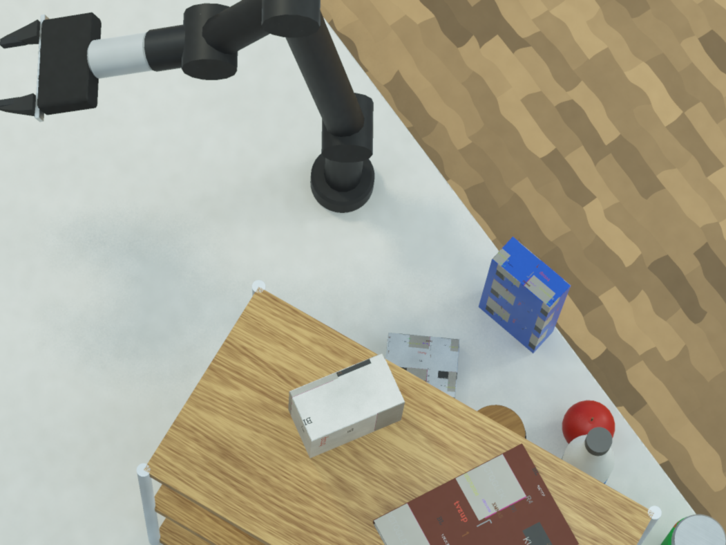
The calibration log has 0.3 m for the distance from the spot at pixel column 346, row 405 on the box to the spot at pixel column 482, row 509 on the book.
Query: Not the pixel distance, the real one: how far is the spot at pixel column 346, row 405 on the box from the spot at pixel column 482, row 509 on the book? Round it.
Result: I get 0.3 m.
